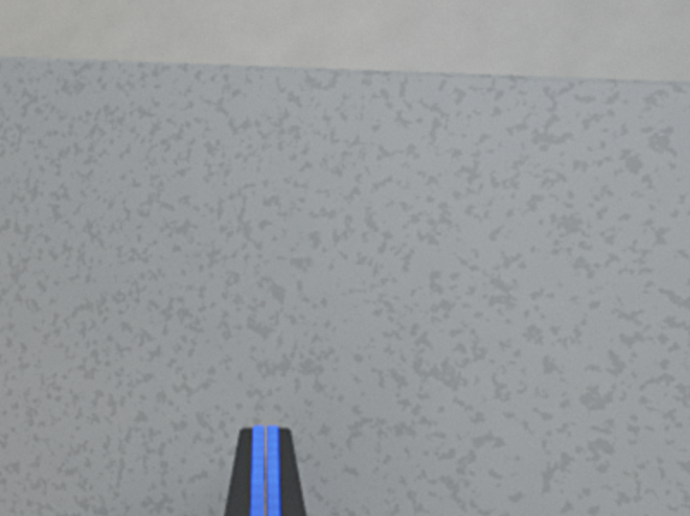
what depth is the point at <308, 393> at Around 132 millimeters
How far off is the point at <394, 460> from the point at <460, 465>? Around 15 millimeters
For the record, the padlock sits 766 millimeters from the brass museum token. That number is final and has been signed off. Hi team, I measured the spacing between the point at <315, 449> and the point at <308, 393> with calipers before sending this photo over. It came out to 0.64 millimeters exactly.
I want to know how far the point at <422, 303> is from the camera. Around 130 millimeters
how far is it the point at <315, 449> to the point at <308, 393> I think there's been a mix-up: it looks like 14 millimeters, not 0.64 millimeters.
